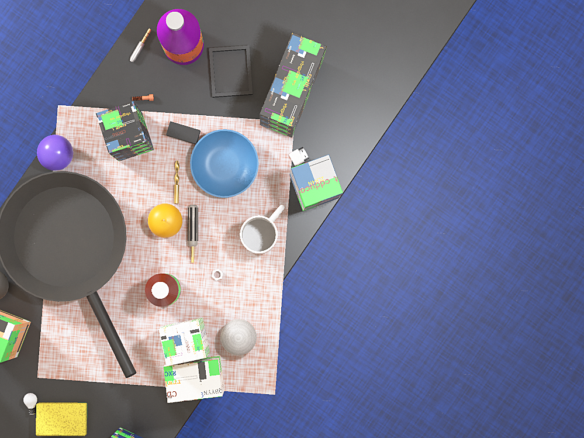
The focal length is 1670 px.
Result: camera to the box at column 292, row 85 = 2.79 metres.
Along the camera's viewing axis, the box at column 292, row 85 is 2.79 metres out.
